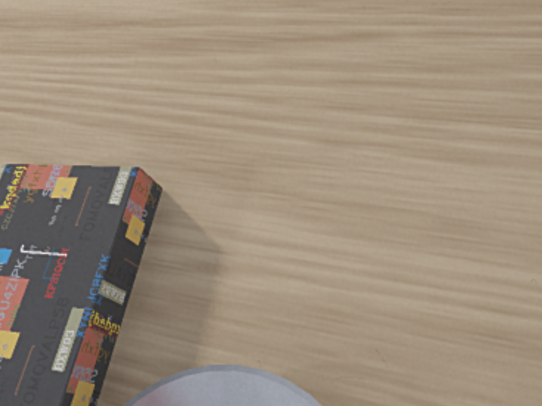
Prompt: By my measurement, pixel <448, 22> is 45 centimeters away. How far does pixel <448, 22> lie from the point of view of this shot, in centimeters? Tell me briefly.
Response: It's 45 centimeters.

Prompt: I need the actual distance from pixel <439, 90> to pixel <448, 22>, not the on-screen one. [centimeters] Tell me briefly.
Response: It comes to 6.5 centimeters.

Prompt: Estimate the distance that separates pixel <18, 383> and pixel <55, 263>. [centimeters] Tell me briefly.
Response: It comes to 8.4 centimeters.

